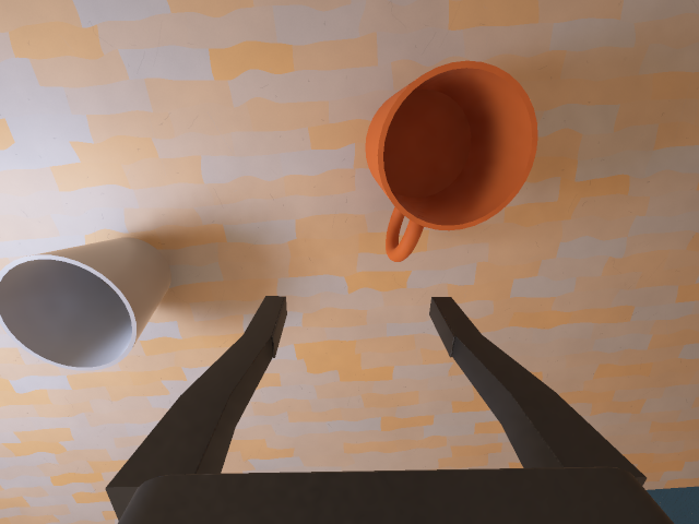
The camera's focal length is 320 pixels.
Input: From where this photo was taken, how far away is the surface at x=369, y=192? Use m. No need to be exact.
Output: 0.26 m
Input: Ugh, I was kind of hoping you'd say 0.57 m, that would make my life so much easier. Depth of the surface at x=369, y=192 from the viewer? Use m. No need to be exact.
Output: 0.26 m
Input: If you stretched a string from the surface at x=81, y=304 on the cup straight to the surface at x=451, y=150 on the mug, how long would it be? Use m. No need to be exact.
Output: 0.32 m
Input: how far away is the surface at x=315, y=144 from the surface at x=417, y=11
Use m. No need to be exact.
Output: 0.11 m
